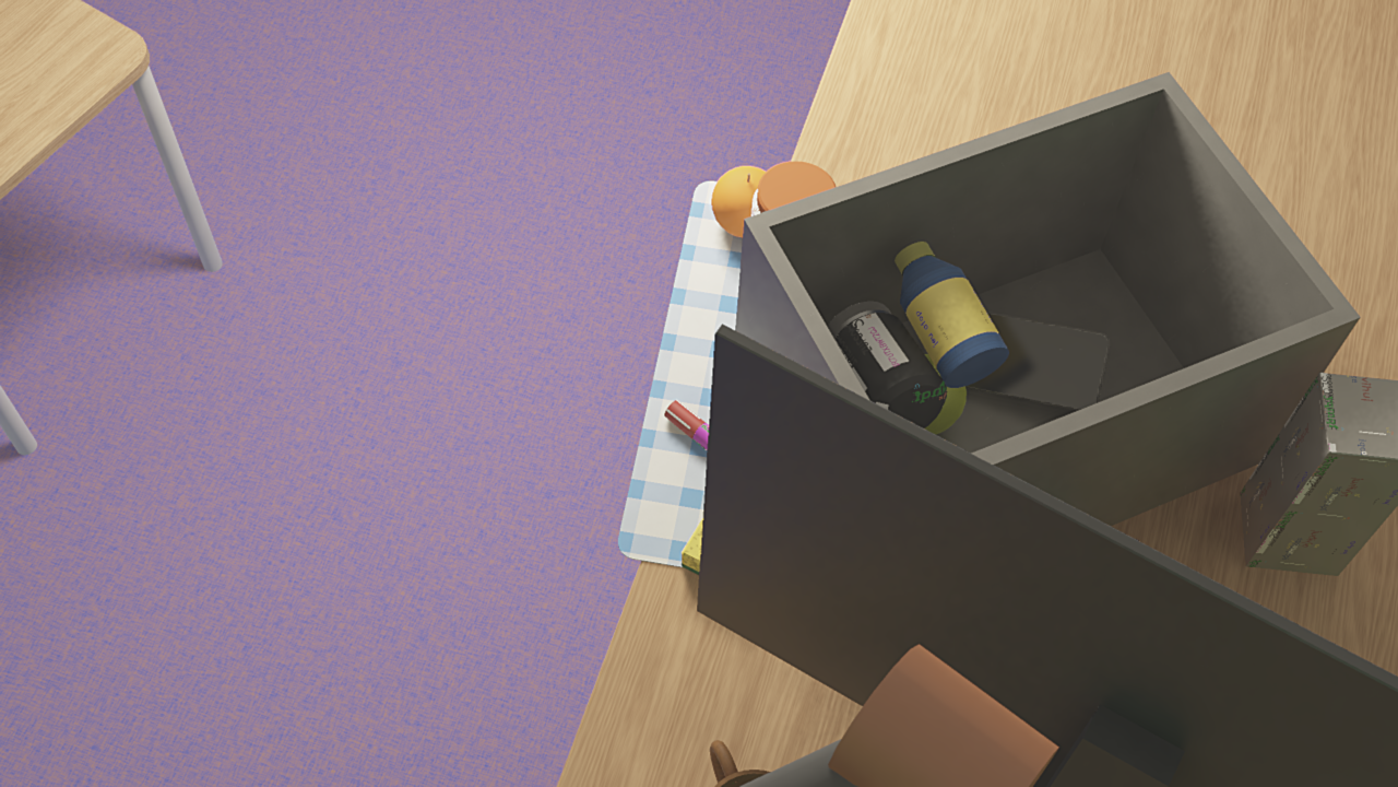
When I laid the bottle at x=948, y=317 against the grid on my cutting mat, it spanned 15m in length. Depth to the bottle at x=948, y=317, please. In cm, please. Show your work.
15m can't be right, so I'll go by the picture.
True span ≈ 12.1 cm
Edge pixels: (907, 246), (982, 377)
Apparent span = √((982 − 907)² + (377 − 246)²) = 151 px
Focal length ≈ 1650 px
Distance = focal length × true span ÷ apparent span = 1650 × 12.1 ÷ 151 = 132.2 cm
